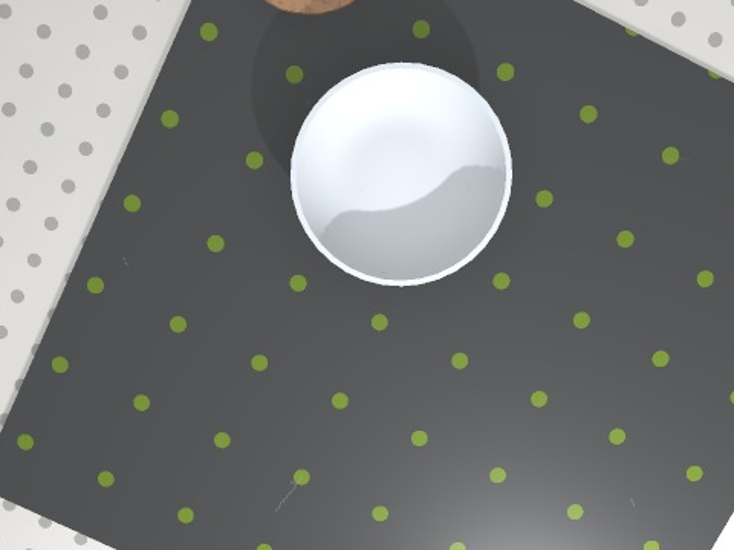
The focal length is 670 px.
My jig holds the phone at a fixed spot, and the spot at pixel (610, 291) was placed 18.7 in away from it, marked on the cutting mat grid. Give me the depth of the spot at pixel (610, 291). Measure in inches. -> 18.7 in
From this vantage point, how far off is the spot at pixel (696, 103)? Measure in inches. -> 18.2 in
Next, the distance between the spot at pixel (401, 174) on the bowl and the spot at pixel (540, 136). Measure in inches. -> 3.9 in
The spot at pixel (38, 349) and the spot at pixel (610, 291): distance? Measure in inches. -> 15.9 in
